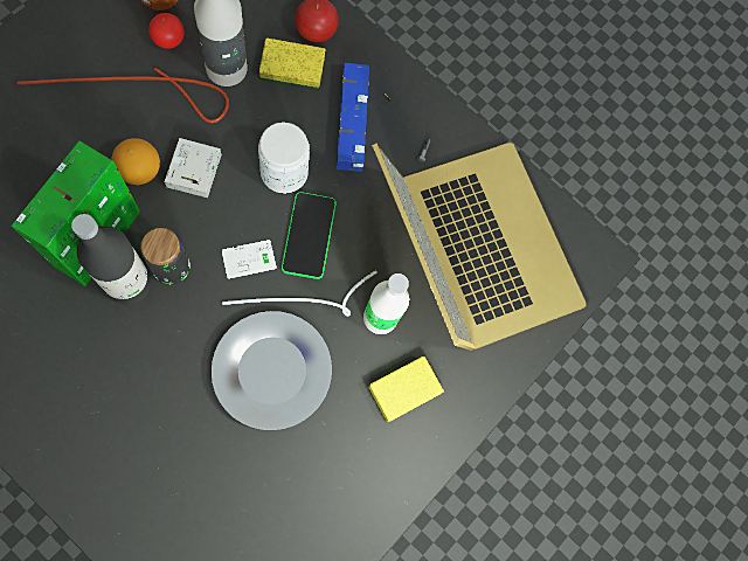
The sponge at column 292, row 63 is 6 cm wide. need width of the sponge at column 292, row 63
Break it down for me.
True size = 6.0 cm (your figure)
Answer: 6.0 cm
